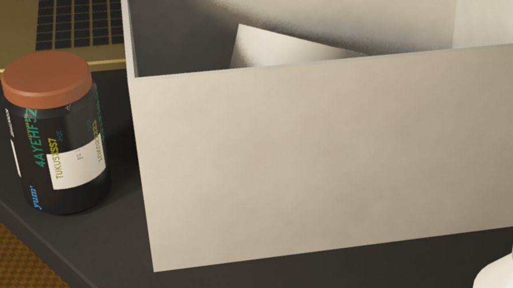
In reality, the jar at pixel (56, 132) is 71 millimeters wide.
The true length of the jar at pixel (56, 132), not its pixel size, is 131 millimeters.
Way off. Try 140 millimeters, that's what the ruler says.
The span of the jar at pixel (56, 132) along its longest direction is 140 millimeters.
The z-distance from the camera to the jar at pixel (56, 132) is 792 millimeters.
